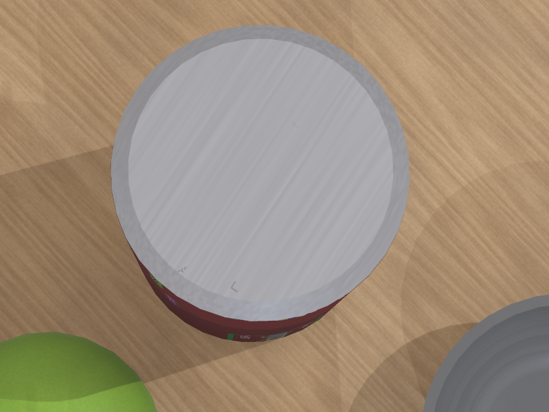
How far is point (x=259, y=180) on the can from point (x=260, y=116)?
14 mm
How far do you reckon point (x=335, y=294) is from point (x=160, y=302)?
126 mm
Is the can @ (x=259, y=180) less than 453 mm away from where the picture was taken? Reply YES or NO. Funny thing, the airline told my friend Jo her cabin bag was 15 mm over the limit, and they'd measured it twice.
YES
